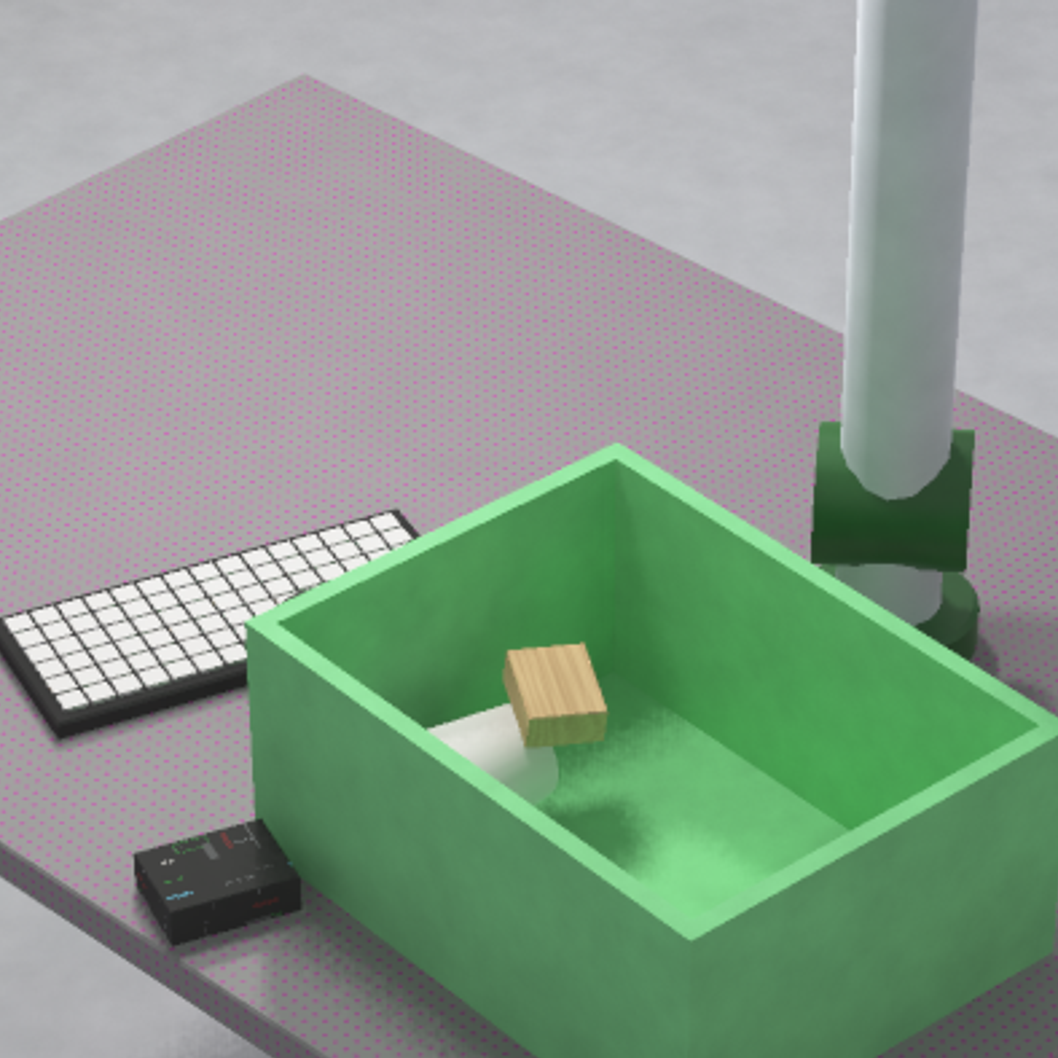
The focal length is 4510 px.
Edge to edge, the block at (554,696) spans 0.06 m.
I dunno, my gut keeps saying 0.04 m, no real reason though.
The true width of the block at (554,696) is 0.06 m.
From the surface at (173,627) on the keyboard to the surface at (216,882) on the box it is 0.29 m.
